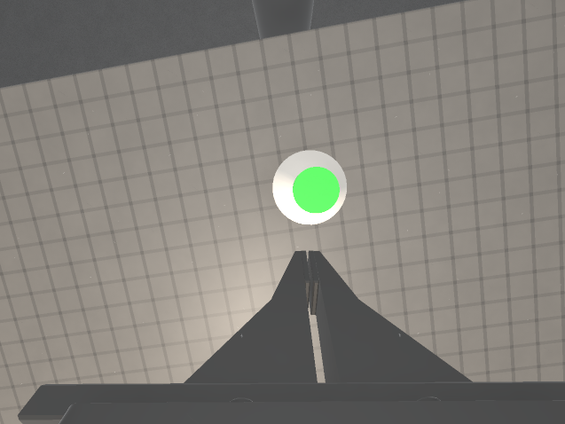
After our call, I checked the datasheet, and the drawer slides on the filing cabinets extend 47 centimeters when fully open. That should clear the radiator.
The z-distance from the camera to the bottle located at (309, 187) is 16.1 centimeters.
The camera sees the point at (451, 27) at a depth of 31.3 centimeters.
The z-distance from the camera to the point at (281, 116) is 33.2 centimeters.
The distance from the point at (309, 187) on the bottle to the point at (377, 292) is 26.3 centimeters.
